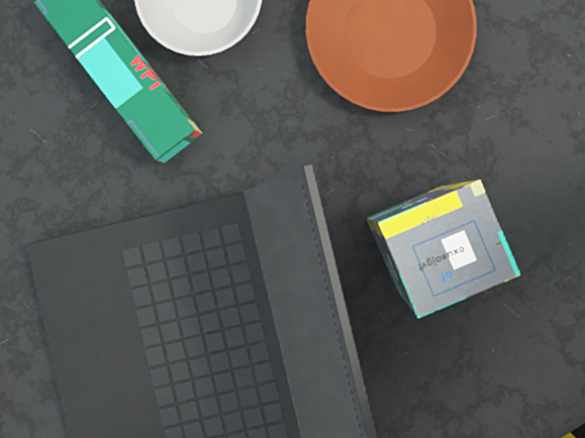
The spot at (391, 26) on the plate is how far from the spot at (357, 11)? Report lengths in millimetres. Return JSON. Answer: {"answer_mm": 36}
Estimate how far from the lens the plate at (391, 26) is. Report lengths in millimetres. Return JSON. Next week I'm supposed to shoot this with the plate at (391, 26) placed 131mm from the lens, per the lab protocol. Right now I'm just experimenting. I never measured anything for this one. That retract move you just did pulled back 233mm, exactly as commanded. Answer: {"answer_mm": 699}
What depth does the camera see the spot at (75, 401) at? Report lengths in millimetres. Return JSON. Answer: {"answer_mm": 714}
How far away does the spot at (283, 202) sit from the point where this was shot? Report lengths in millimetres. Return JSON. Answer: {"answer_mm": 579}
